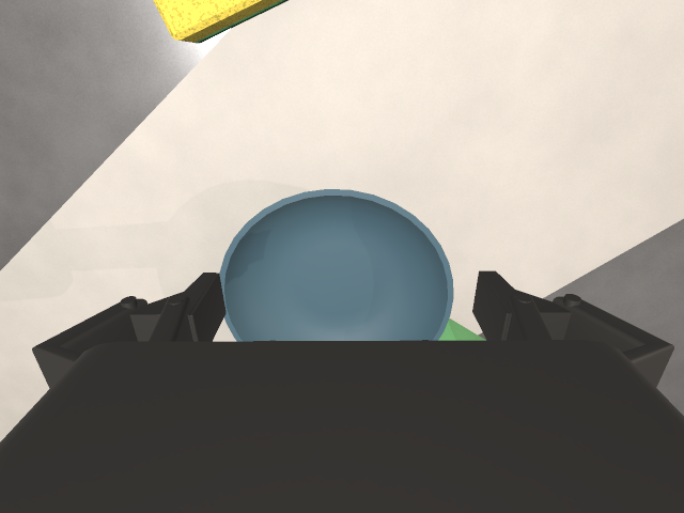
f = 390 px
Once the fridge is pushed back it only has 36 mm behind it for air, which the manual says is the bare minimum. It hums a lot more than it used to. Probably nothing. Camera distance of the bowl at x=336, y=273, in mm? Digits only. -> 222
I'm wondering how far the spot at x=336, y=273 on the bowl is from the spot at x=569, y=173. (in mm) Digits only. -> 133
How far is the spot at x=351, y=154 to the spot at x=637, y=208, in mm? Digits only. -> 156
